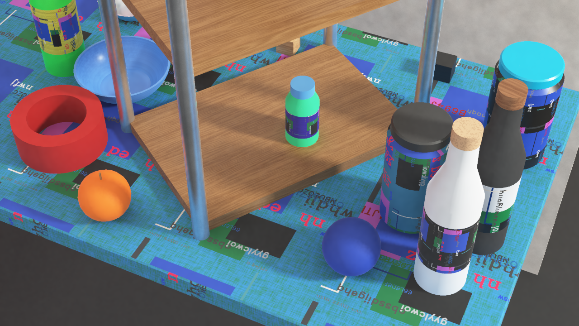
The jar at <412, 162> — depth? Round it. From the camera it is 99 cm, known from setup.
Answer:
99 cm
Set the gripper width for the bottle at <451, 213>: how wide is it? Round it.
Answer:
about 6 cm
